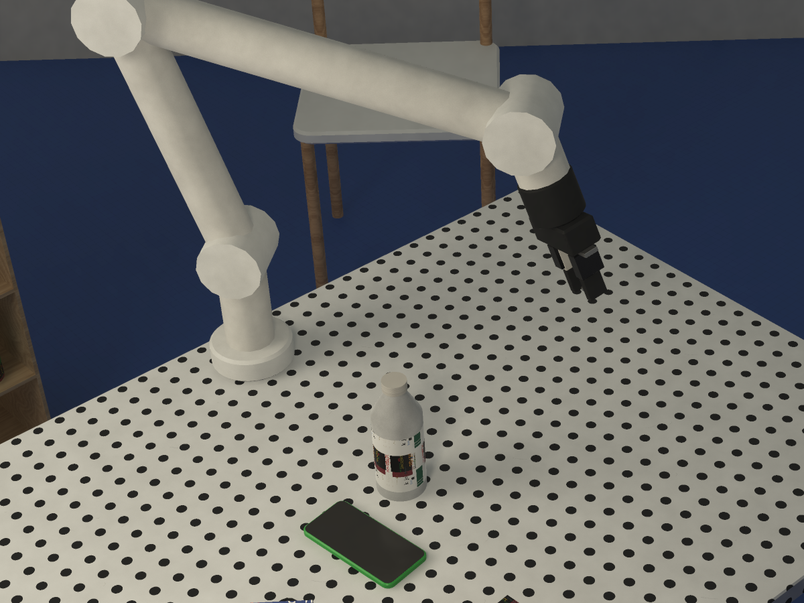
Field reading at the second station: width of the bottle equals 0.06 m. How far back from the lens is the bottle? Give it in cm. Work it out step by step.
Physical size = 6.0 cm (as stated)
Opposite edges: (372, 438), (423, 434)
Size in pixels = √((423 - 372)² + (438 - 434)²) = 51 px
Focal length ≈ 1490 px
Depth = focal length · physical size / size in pixels = 1490 · 6.0 / 51 = 175.3 cm
